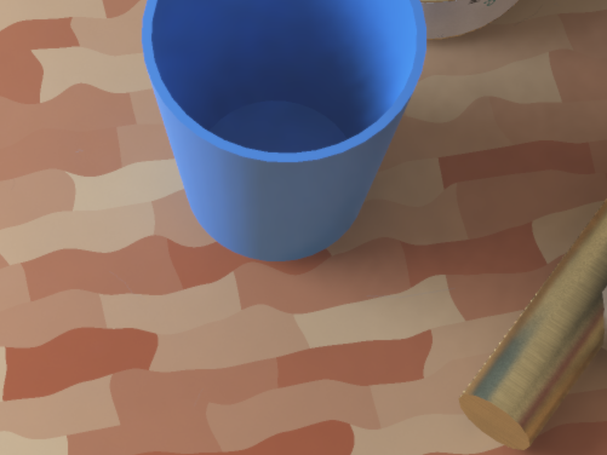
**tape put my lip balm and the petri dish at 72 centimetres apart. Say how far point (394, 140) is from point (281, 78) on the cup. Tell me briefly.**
Approximately 4.4 centimetres.

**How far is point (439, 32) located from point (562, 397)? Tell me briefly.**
Somewhere around 13.8 centimetres.

